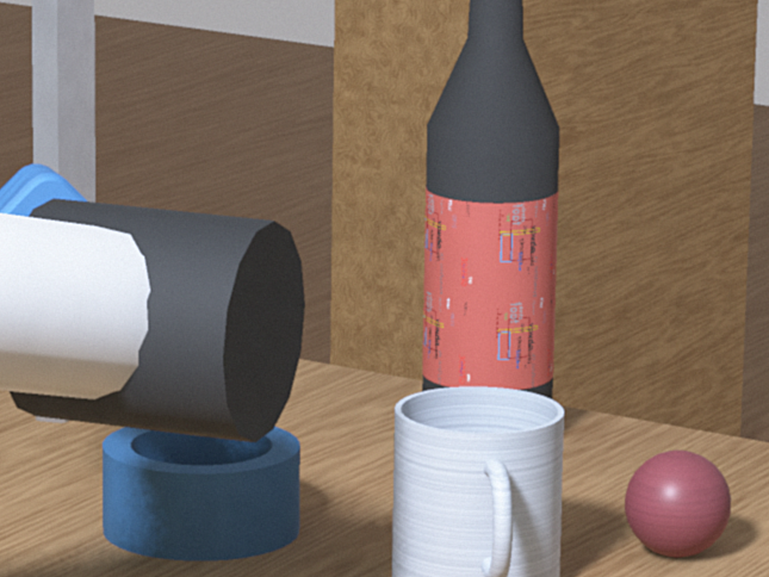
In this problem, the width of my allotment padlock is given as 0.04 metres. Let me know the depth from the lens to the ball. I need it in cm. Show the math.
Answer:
True span ≈ 5.5 cm
Edge pixels: (625, 503), (730, 503)
Apparent span = 730 - 625 = 105 px
Focal length ≈ 3960 px
Distance from the camera = focal length × true span / apparent span = 3960 × 5.5 / 105 = 207.4 cm
